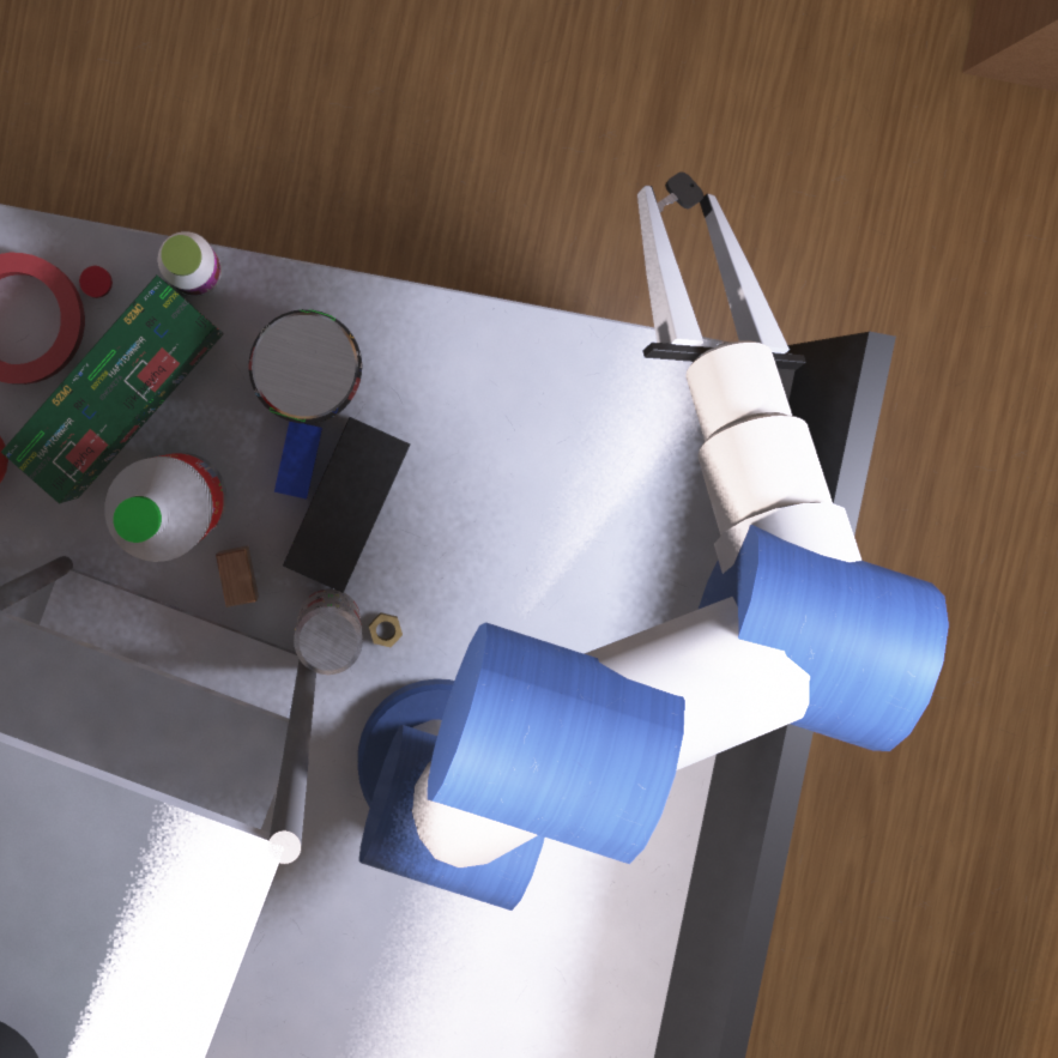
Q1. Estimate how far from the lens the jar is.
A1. 1169 millimeters.

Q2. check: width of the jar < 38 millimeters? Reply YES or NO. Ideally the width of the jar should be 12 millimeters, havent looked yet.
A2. NO.

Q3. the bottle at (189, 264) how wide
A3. 42 millimeters.

